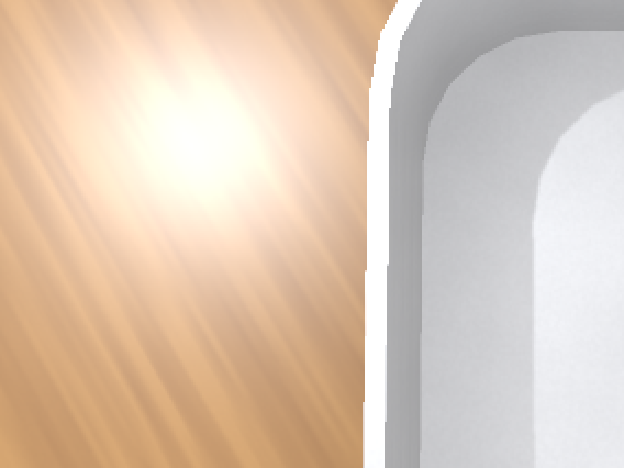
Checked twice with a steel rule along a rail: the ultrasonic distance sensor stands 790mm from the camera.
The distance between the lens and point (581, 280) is 149mm.
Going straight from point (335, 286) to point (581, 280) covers 41mm.
